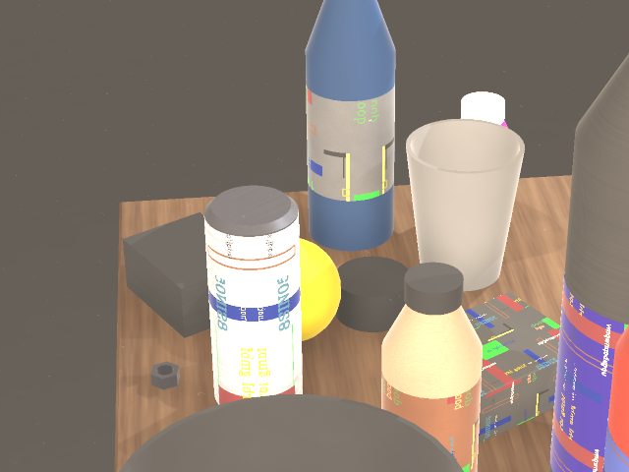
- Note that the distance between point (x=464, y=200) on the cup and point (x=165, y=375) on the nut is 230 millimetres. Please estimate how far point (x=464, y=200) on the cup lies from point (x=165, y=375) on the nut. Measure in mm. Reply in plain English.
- 230 millimetres
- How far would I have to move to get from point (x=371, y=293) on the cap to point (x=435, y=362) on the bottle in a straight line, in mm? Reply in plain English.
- I get 212 millimetres.
